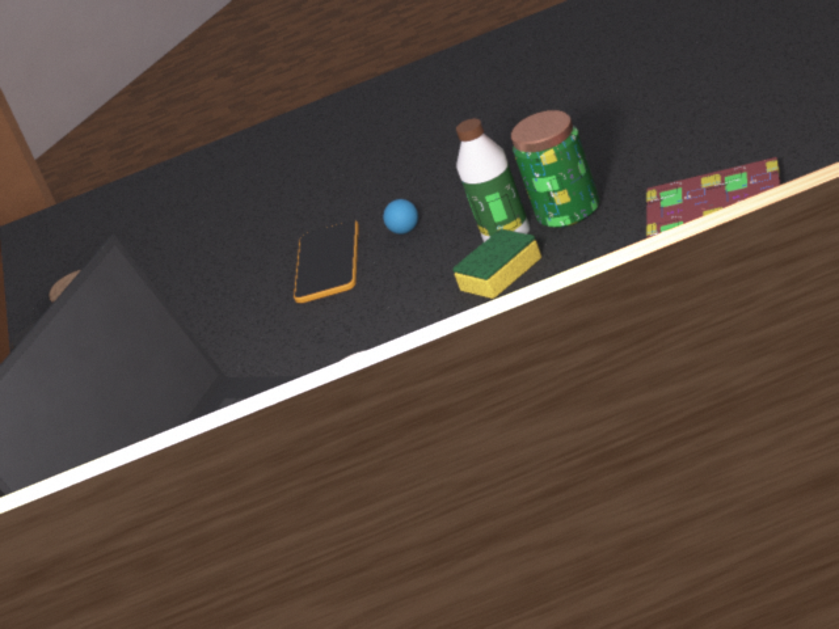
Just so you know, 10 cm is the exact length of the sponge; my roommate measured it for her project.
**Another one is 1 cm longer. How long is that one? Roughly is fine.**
11 cm

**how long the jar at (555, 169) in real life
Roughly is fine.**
14 cm

